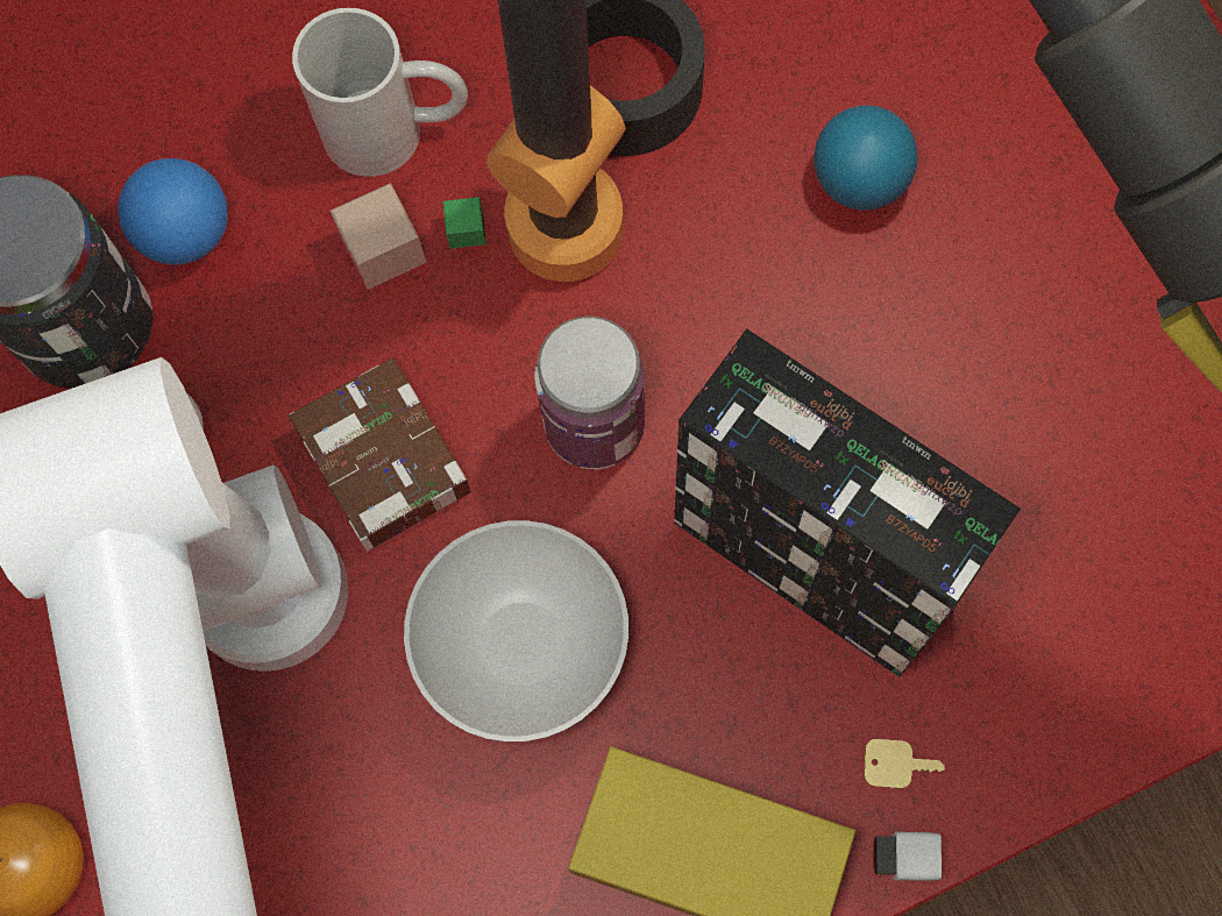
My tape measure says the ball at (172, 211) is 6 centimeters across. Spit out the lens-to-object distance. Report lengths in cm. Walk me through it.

Actual size = 6.0 cm (from the question)
Edge pixels: (124, 235), (219, 187)
Apparent size = sqrt((219 - 124)**2 + (235 - 187)**2) = 106 px
Focal length ~ 1720 px
Depth = focal length * actual size / apparent size = 1720 * 6.0 / 106 = 97.4 cm
